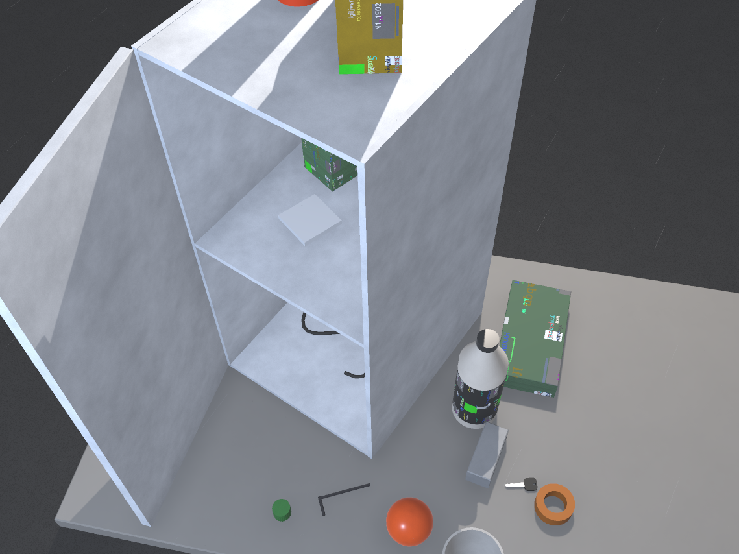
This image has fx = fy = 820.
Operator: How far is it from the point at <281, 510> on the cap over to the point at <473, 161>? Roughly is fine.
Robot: 56 cm.
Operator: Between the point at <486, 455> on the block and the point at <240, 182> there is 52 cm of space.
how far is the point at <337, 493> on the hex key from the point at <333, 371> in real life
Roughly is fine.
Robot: 20 cm.
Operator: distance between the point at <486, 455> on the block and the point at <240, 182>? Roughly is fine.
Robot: 52 cm.
